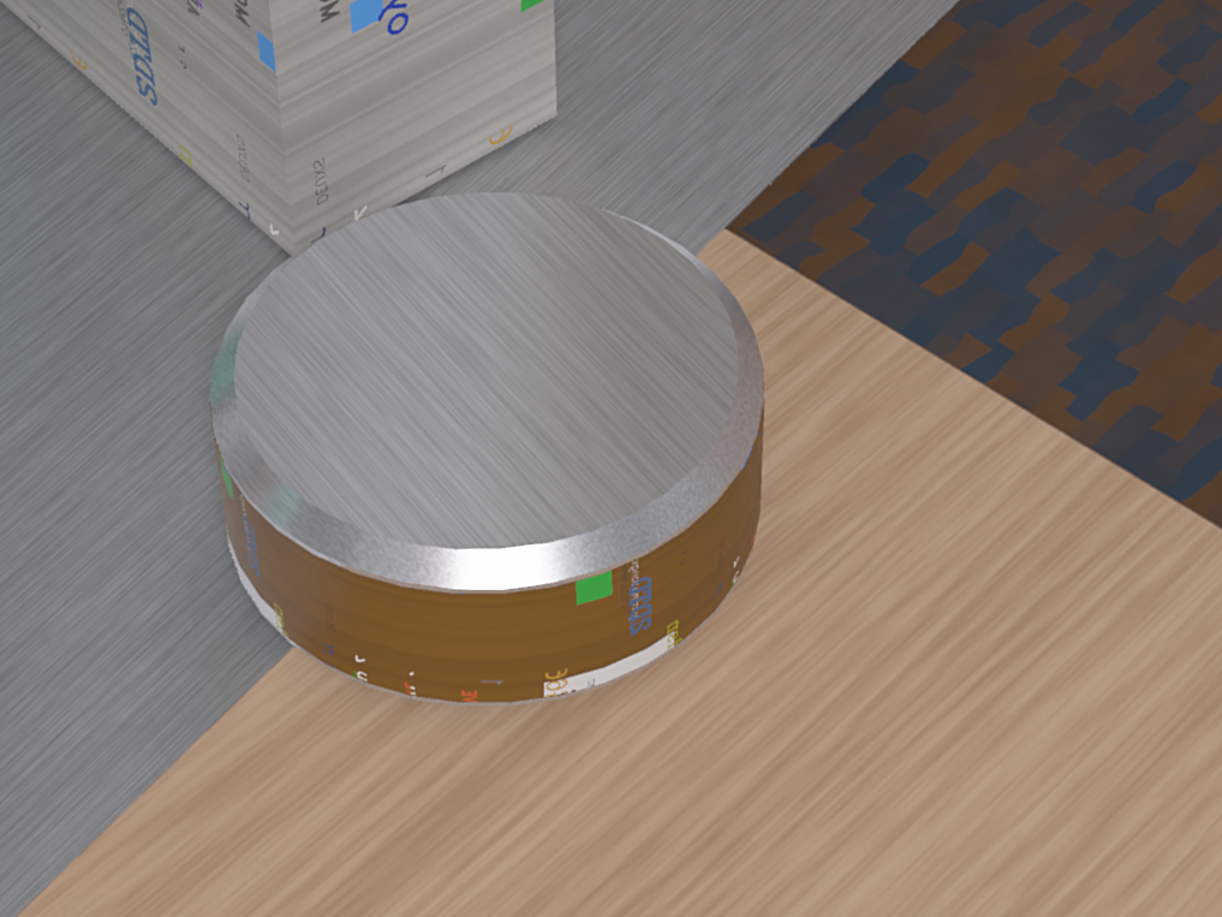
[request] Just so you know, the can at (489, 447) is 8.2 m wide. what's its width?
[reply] About 8.2 centimeters, going by the photo. Is 8.2 m a typo?
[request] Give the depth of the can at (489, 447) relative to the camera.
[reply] Around 49 centimeters.
